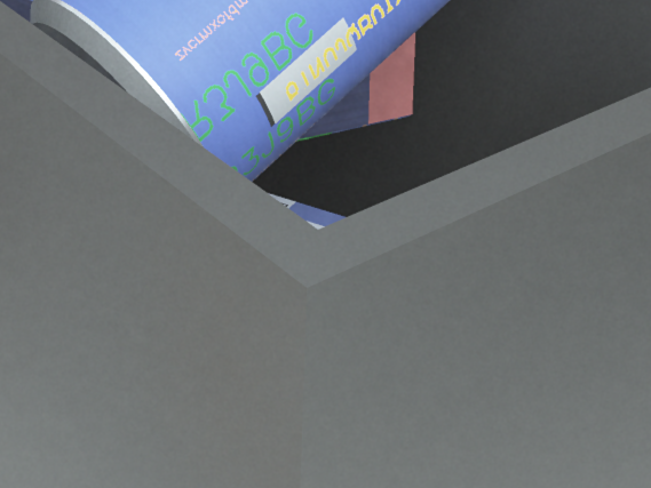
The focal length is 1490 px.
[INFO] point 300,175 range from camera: 0.57 meters
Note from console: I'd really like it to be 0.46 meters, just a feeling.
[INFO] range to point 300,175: 0.57 meters
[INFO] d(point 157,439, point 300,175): 0.29 meters
